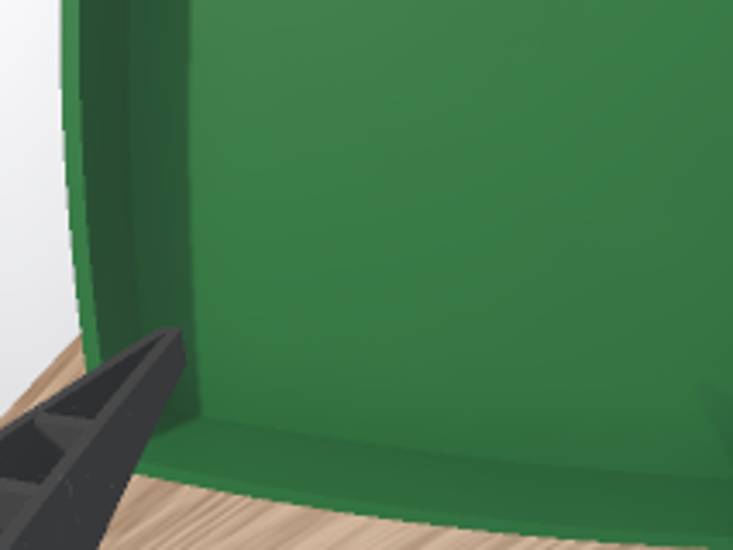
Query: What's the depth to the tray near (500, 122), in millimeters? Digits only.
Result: 260
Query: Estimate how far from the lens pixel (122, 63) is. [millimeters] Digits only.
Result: 271
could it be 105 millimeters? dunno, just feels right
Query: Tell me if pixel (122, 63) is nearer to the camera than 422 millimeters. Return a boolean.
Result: True
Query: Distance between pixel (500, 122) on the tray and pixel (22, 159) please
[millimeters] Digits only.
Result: 179
